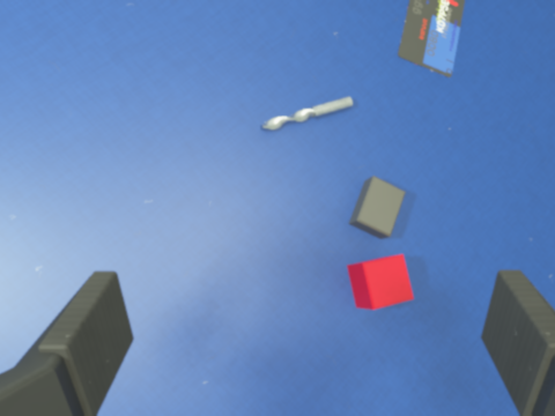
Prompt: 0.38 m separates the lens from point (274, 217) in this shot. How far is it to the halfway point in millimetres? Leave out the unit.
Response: 190

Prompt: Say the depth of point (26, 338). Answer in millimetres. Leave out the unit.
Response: 325

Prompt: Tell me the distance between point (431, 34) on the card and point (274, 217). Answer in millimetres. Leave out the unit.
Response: 273

